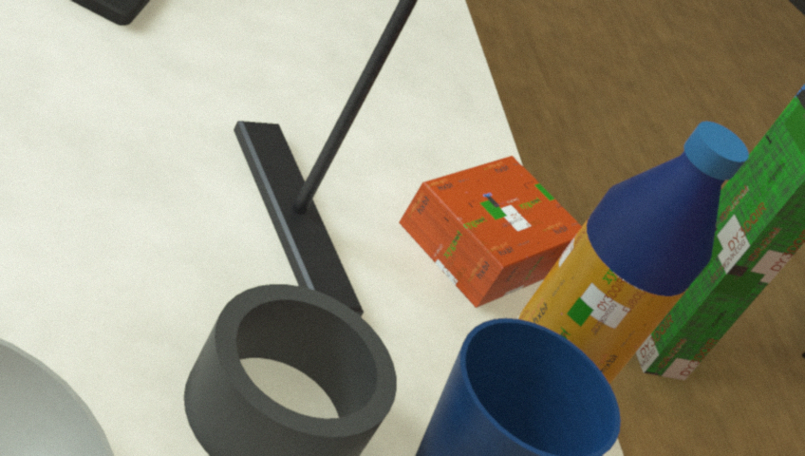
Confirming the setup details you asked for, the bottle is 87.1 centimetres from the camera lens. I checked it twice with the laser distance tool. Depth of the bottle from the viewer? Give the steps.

Distance from the camera = 87.1 cm (from the question)
There's nothing to calculate: the depth is 87.1 cm.
